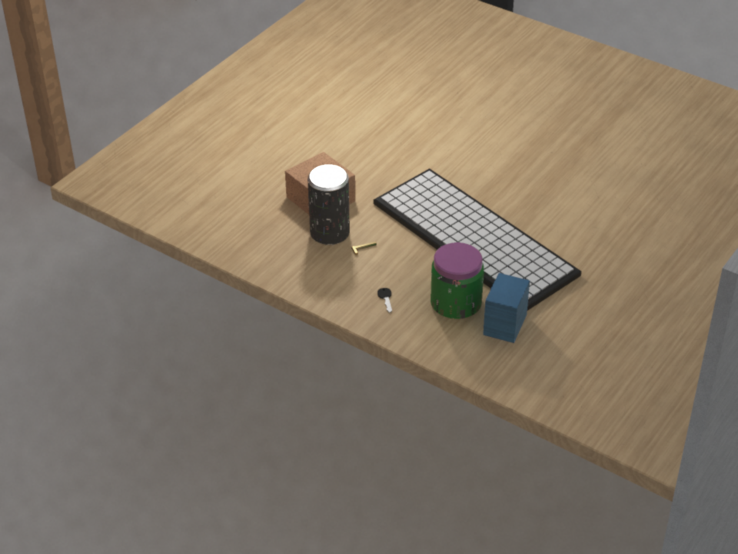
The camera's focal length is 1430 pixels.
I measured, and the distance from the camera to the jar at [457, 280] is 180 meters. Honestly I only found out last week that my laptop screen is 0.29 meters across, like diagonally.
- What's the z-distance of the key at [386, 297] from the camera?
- I'd say 2.25 meters.
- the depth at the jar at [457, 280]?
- 180 meters can't be right. It looks like about 2.16 meters.
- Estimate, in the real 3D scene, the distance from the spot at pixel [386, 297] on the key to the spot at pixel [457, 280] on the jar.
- Approximately 0.14 meters.
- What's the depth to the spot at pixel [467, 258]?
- The depth is 2.18 meters.
